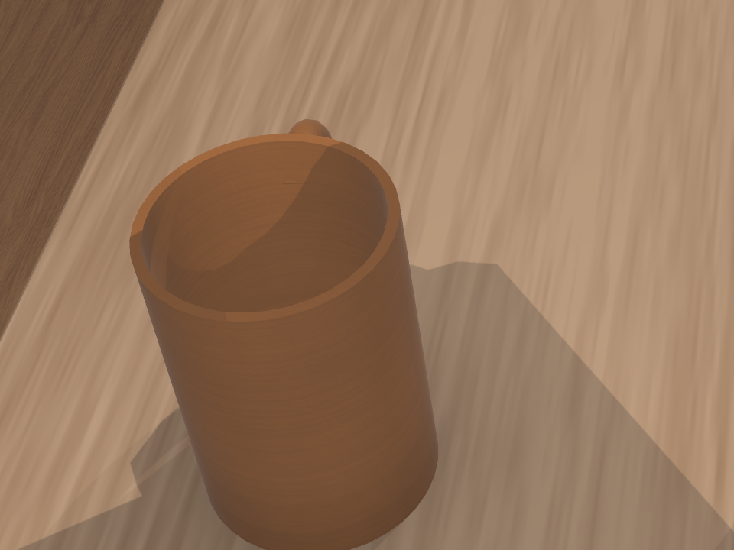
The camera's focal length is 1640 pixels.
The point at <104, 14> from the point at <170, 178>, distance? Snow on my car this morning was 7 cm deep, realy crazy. approx. 156 cm
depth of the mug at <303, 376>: approx. 40 cm
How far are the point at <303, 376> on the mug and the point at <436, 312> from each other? approx. 12 cm
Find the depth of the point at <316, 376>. approx. 40 cm
